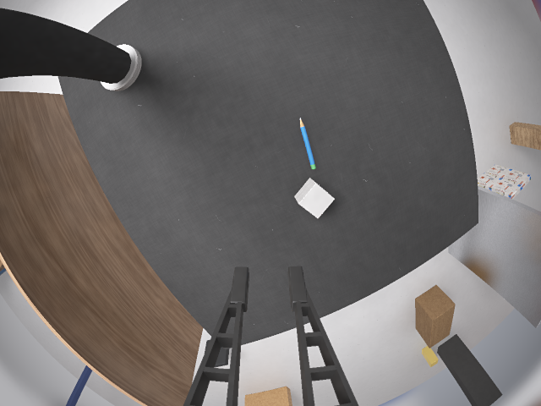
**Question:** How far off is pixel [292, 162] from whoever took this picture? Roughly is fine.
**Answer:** 39 centimeters.

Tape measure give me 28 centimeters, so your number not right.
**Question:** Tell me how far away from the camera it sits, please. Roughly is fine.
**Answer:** 28 centimeters.

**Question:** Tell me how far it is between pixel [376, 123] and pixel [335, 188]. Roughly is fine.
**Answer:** 11 centimeters.

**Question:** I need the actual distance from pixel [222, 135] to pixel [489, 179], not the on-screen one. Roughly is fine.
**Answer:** 140 centimeters.

